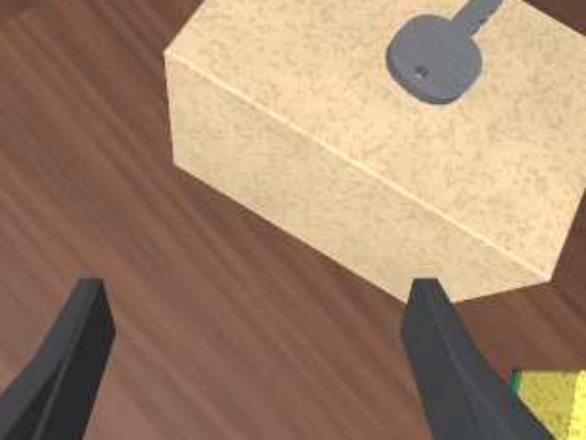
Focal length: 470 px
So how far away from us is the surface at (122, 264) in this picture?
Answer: approx. 0.189 m
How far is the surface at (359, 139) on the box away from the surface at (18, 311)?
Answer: approx. 0.145 m
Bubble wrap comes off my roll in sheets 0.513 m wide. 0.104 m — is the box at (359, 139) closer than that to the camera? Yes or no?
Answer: no
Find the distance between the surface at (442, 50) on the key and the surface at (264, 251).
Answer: approx. 0.103 m
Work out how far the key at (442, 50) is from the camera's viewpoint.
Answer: approx. 0.145 m
